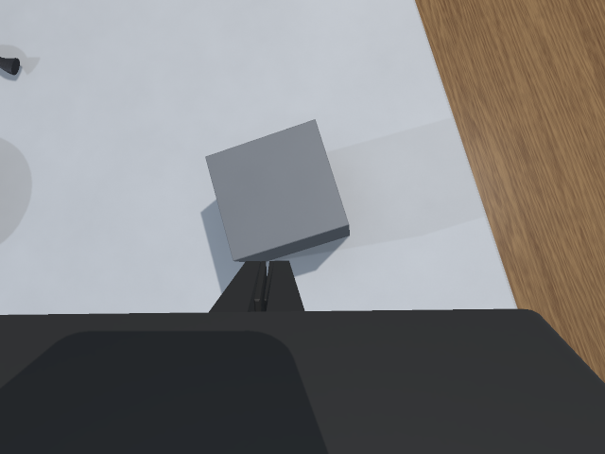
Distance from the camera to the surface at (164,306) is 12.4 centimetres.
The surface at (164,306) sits 12.4 centimetres from the camera.
